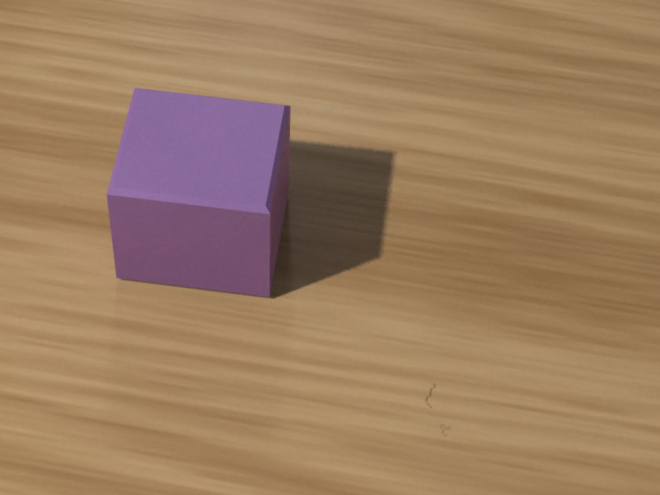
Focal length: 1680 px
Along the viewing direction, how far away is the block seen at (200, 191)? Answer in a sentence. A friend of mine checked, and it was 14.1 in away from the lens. The block seen at (200, 191) is at a depth of 14.1 in.
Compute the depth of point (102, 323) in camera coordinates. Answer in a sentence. The depth of point (102, 323) is 14.8 in.
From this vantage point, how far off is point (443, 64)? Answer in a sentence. The camera sees point (443, 64) at a depth of 16.8 in.
